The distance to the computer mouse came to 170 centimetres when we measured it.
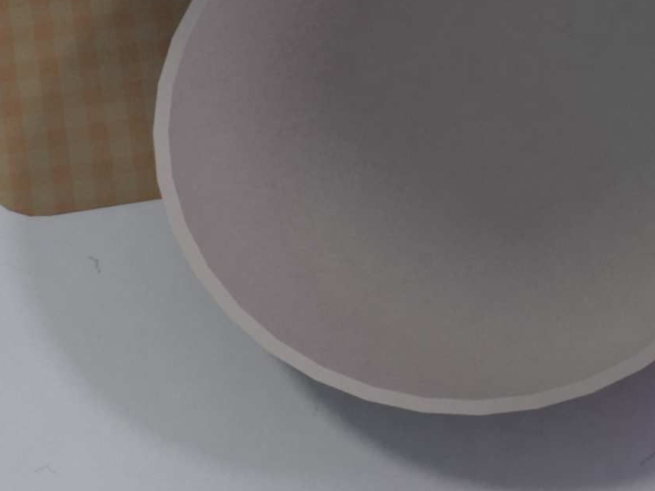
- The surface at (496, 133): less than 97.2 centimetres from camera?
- Yes
